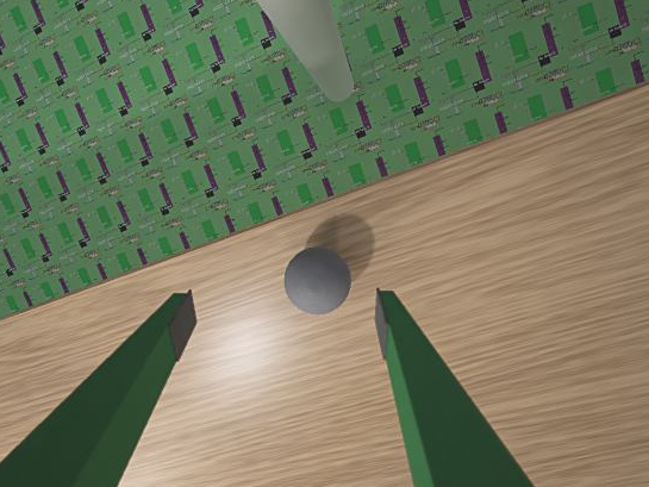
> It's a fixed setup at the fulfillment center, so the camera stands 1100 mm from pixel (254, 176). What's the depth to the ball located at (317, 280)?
208 mm
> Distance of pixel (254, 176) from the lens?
1100 mm
